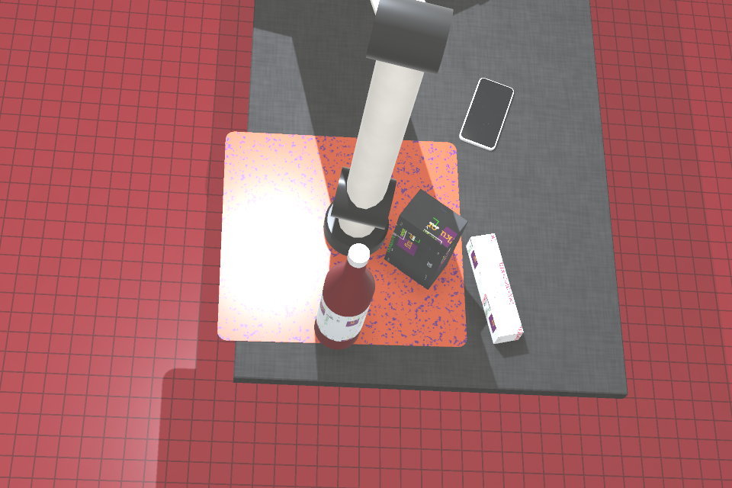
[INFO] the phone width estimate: 0.07 meters
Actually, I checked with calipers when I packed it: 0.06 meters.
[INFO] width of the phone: 0.06 meters
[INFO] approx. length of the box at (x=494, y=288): 0.17 meters
